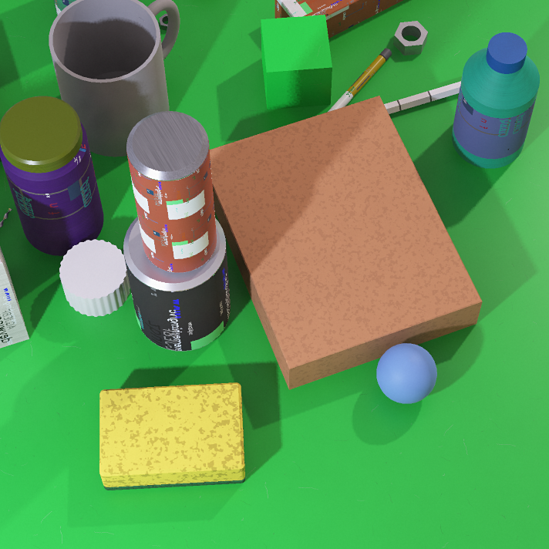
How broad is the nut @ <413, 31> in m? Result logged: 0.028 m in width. 0.028 m.
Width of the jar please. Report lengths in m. 0.064 m.
